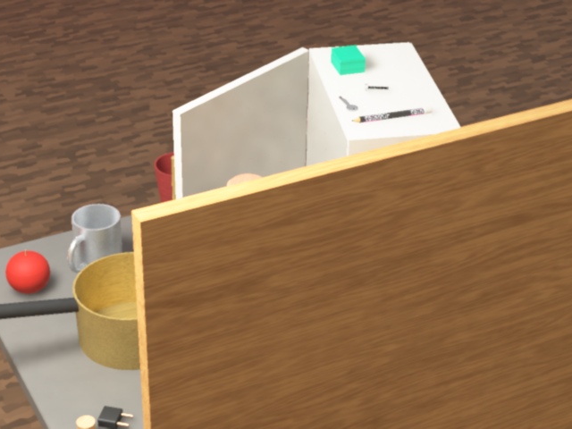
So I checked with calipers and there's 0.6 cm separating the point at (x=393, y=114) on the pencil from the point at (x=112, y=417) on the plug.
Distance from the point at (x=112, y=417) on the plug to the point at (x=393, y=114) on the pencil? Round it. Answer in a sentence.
Roughly 0.6 m. The 0.6 cm figure must have the wrong number or unit.

